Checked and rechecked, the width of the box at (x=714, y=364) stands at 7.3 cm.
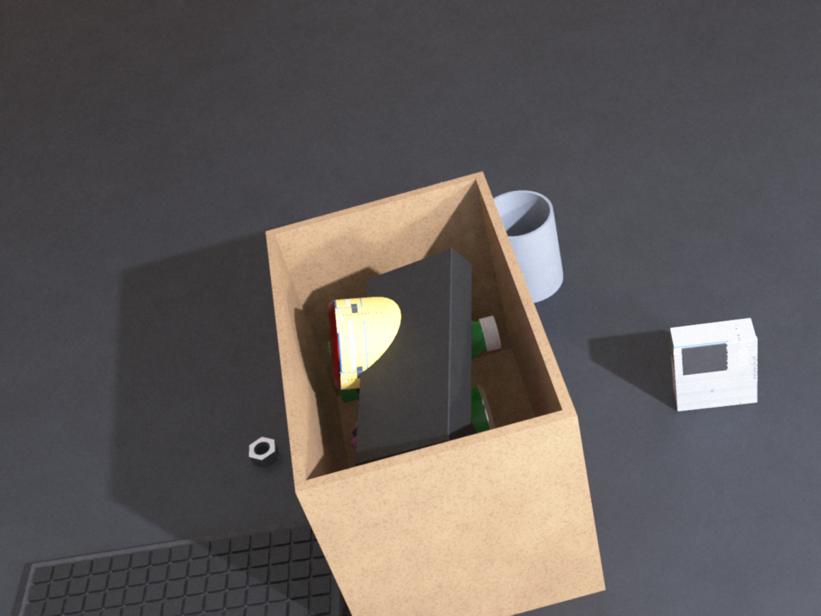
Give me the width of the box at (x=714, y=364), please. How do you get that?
Real size = 7.3 cm, as given
So the width is 7.3 cm.
